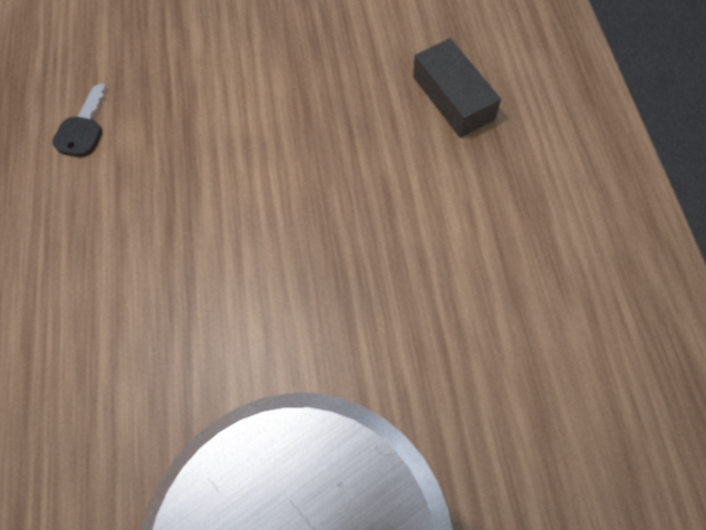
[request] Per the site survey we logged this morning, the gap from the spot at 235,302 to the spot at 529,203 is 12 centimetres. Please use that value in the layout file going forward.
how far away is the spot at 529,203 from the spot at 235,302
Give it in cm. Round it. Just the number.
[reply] 12
